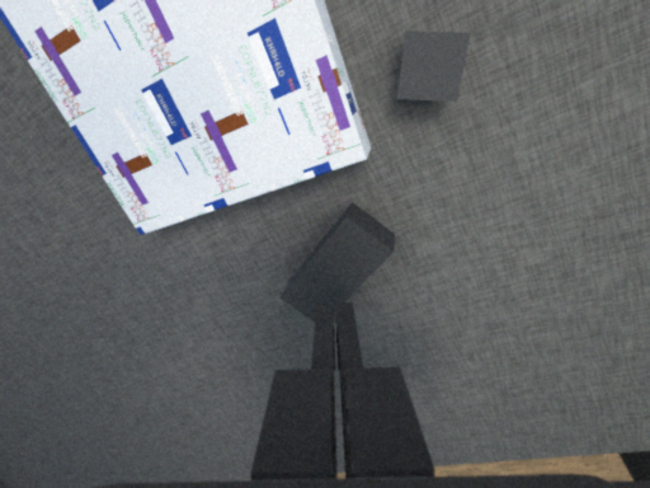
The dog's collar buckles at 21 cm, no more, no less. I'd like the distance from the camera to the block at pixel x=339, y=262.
Looks like 21.2 cm.
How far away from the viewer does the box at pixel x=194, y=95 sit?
The camera is 17.7 cm from the box at pixel x=194, y=95.
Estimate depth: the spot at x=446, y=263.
22.5 cm or so.
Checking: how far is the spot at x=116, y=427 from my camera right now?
Estimated at 42 cm.
